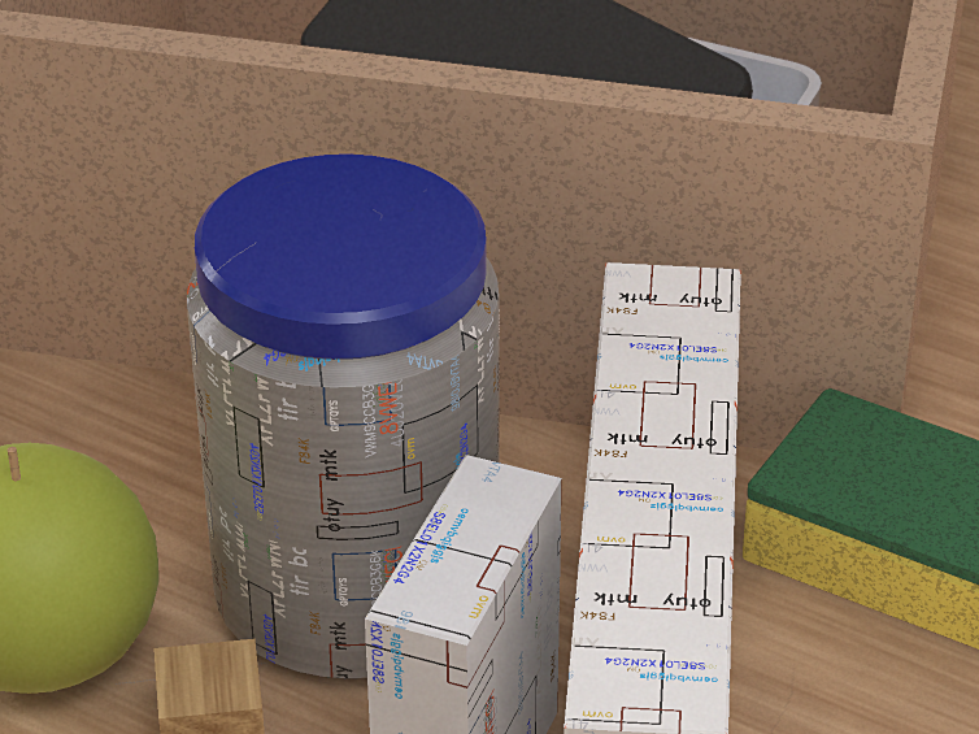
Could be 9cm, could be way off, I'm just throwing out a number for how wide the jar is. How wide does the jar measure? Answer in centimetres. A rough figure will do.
8

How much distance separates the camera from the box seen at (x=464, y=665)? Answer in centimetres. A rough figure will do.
69

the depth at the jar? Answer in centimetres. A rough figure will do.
72

